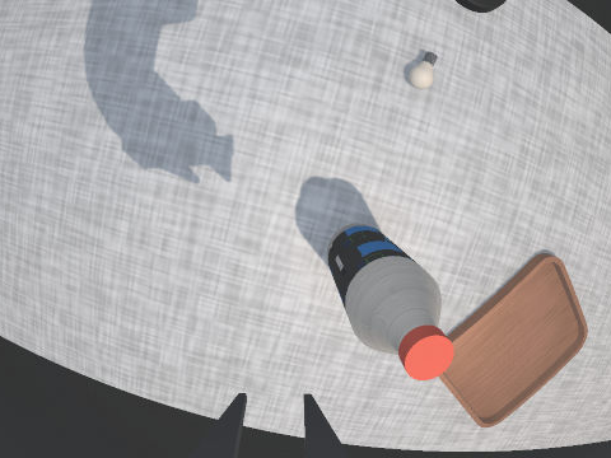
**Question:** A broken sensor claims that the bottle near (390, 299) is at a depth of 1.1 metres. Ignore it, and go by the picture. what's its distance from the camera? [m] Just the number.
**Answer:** 0.22

